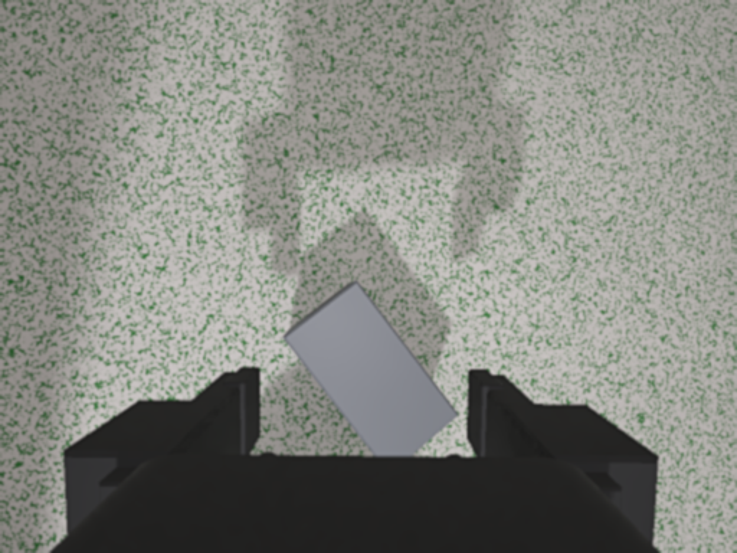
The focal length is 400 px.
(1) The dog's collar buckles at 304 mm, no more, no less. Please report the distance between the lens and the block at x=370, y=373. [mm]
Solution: 167 mm
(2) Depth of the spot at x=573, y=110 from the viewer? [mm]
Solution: 238 mm
